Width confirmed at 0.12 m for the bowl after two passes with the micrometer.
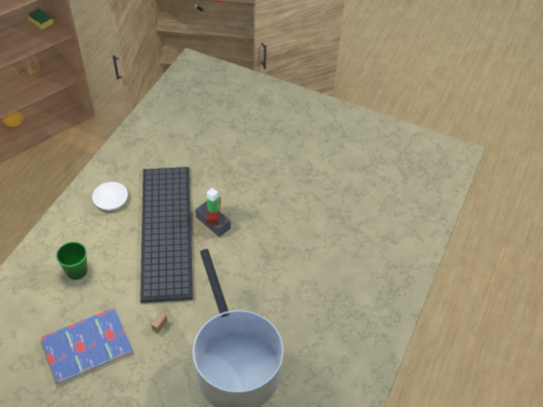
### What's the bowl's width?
0.12 m

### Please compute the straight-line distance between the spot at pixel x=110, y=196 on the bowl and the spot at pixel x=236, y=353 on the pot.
0.8 m

